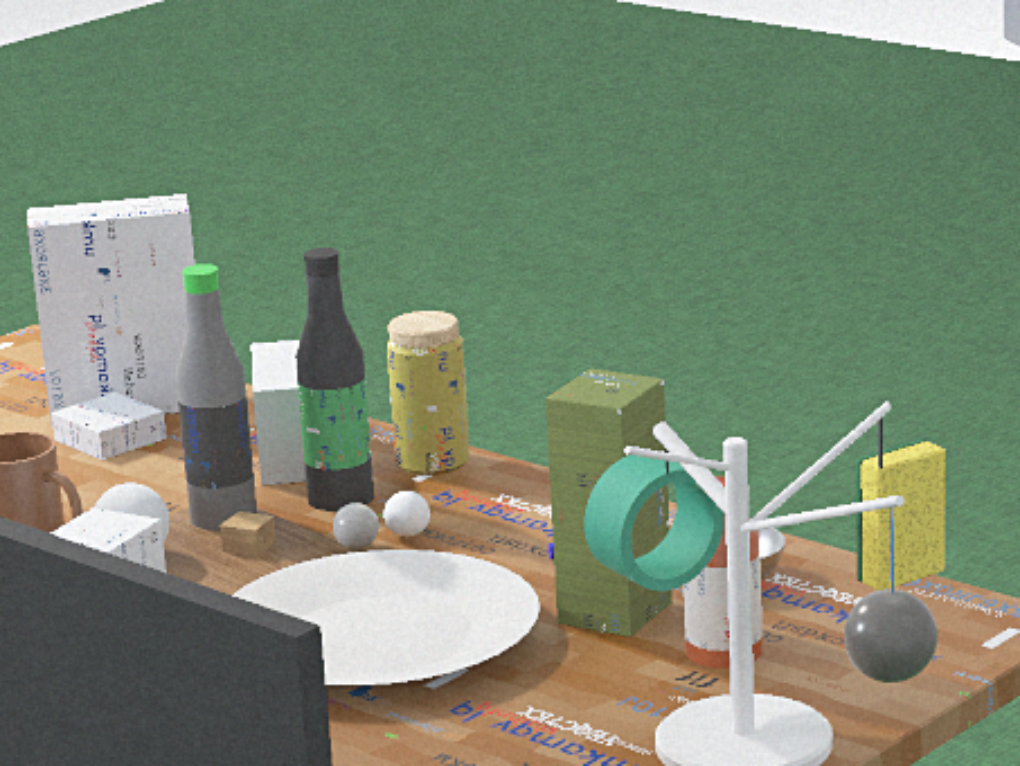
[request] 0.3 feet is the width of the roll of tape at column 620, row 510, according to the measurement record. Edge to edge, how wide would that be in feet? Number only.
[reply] 0.3
